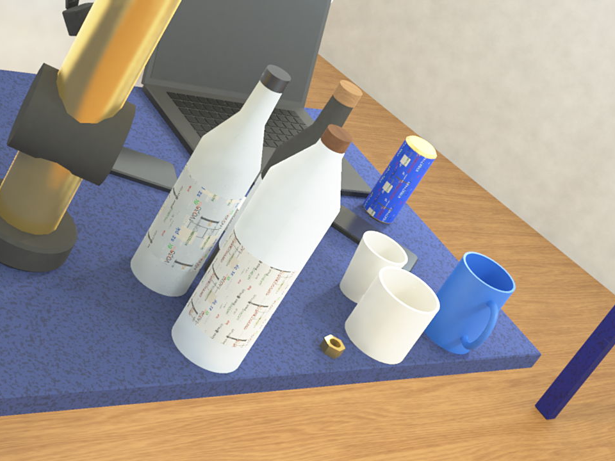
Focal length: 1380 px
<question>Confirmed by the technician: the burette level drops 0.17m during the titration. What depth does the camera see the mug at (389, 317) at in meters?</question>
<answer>About 1.72m</answer>
